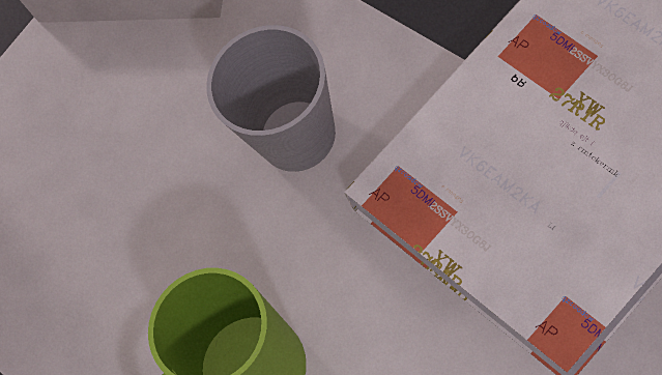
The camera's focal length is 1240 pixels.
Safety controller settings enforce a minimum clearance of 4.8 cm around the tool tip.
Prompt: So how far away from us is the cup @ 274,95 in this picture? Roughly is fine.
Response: 79 cm

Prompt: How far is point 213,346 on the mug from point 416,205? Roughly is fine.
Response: 15 cm

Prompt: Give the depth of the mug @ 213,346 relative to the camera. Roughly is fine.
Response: 75 cm

